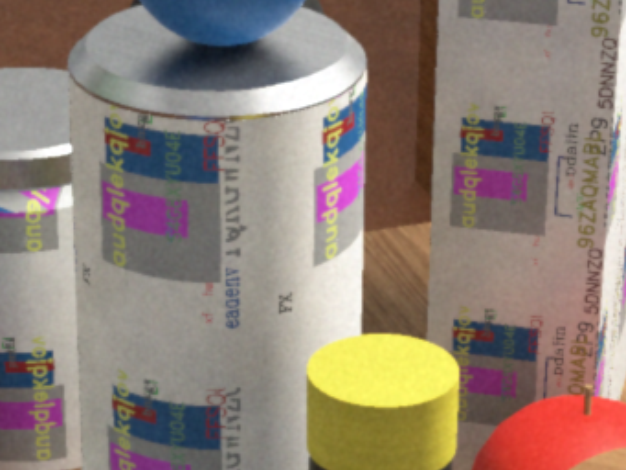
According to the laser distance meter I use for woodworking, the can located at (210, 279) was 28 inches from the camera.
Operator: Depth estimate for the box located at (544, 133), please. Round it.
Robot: Depth: 42 inches.
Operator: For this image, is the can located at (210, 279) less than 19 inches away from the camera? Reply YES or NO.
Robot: NO
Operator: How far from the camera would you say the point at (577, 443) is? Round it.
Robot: Depth: 41 inches.
